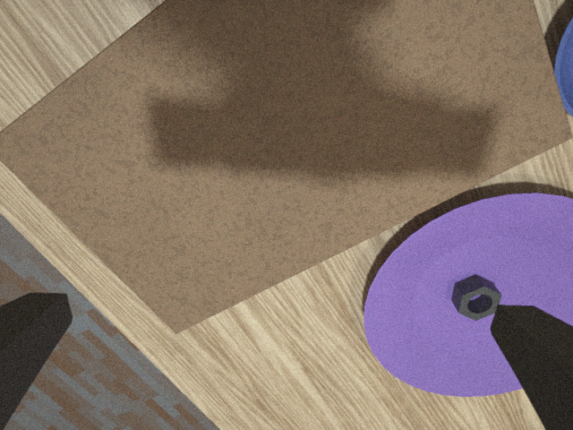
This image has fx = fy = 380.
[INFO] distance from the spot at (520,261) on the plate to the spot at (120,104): 318 mm
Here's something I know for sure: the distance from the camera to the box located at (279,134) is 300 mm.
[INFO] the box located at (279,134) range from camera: 300 mm
